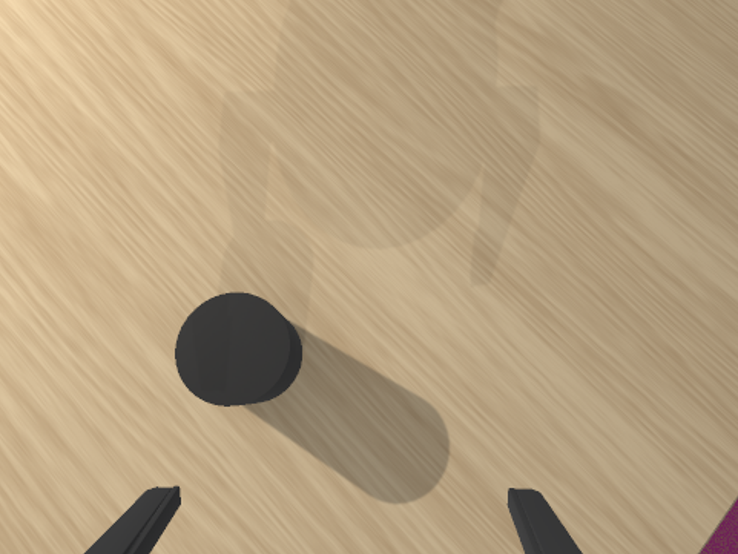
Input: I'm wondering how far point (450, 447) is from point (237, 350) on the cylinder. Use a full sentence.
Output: As the crow flies, point (237, 350) on the cylinder to point (450, 447) is 9 cm.
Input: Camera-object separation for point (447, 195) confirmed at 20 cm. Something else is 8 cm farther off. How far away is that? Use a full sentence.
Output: That comes to 28 cm.
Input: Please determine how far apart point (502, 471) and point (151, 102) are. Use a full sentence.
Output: The 3D distance between point (502, 471) and point (151, 102) comes to 21 cm.
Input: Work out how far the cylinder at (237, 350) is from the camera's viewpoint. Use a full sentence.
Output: In camera coordinates, the cylinder at (237, 350) has a depth of 15 cm.
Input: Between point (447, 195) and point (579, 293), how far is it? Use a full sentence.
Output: The direct distance between point (579, 293) and point (447, 195) works out to 7 cm.
